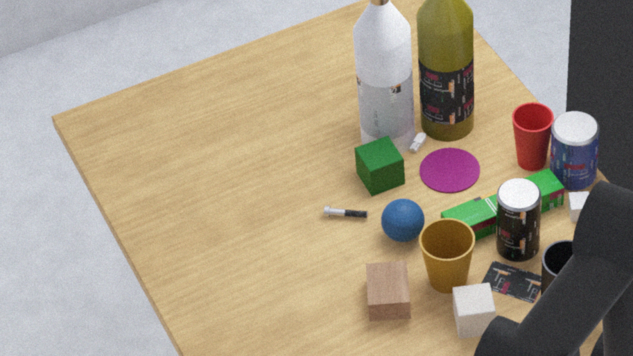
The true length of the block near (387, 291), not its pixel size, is 9 cm.
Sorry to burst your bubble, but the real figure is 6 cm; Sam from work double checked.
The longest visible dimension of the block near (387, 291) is 6 cm.
